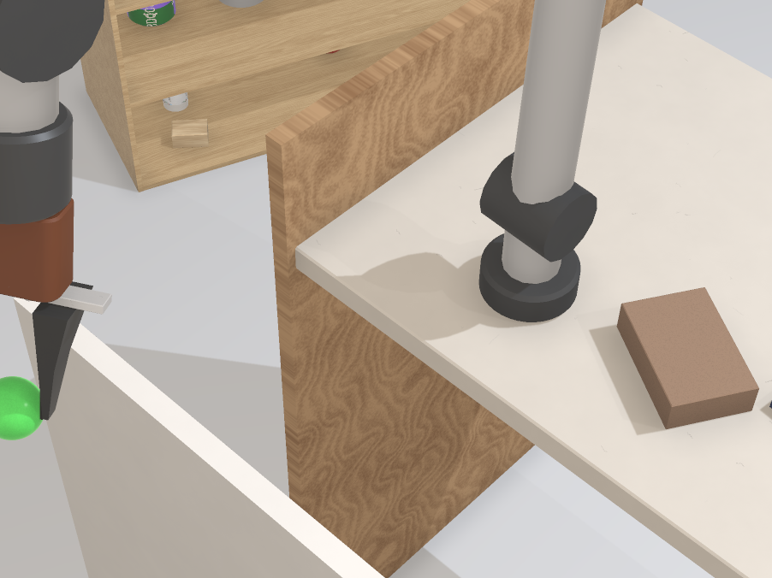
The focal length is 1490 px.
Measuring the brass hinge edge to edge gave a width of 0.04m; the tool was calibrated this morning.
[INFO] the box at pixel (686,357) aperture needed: 0.09m.
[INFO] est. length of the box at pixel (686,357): 0.13m.
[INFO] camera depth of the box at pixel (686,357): 1.29m.
